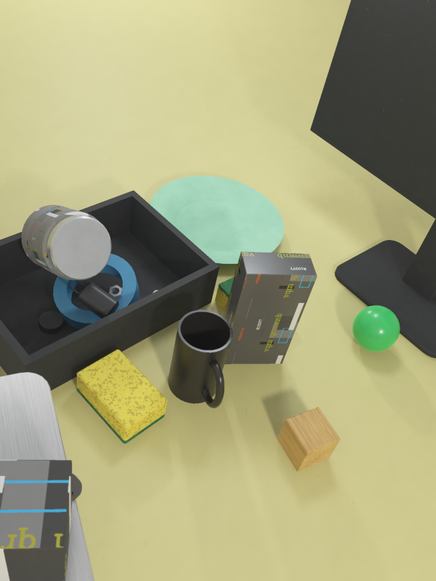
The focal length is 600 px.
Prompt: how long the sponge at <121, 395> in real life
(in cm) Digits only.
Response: 10.3

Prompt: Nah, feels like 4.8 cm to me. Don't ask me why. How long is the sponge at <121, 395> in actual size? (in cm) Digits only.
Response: 10.3

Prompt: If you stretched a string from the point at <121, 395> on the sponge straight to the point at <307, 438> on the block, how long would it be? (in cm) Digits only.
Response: 22.5

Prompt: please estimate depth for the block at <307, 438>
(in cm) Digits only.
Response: 70.4

